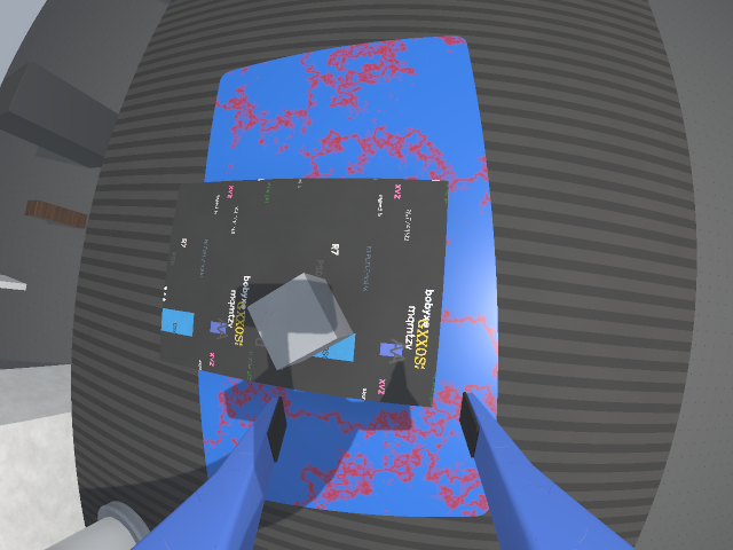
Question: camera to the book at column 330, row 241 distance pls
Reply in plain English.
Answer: Estimated at 0.254 metres.

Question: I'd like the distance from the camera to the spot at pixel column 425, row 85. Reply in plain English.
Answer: Around 0.29 metres.

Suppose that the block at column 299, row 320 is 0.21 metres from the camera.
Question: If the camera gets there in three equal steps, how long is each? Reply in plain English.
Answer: That would be 0.07 metres.

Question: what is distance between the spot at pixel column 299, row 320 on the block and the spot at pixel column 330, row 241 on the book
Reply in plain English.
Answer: 0.07 metres

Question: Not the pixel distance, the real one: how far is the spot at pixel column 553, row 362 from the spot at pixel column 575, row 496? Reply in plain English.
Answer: 0.126 metres

